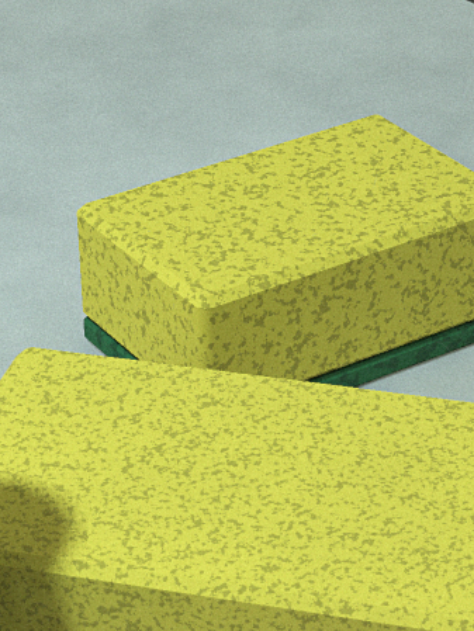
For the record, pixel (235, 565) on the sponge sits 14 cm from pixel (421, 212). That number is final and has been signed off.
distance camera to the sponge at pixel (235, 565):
42 cm
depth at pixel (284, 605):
41 cm
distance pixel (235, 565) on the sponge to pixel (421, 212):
14 cm
